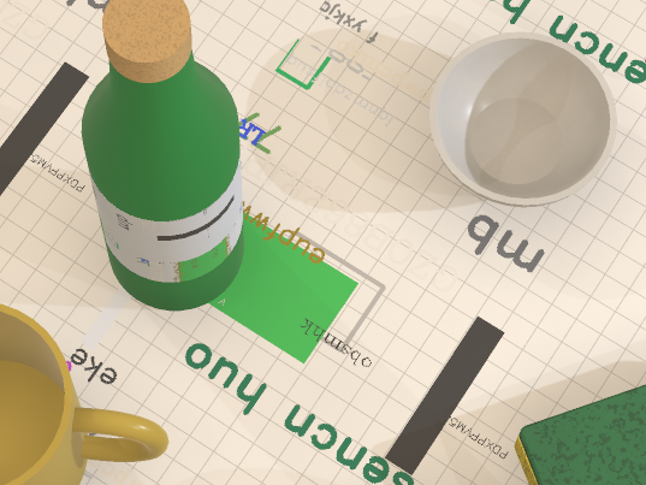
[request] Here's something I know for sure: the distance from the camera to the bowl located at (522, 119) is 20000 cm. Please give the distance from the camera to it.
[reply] 20000 cm can't be right. It looks like about 96.2 cm.
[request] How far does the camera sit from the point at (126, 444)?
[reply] about 88.6 cm
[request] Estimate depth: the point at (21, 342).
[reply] about 88.5 cm
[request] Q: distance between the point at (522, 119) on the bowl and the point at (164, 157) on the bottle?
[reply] about 23.2 cm
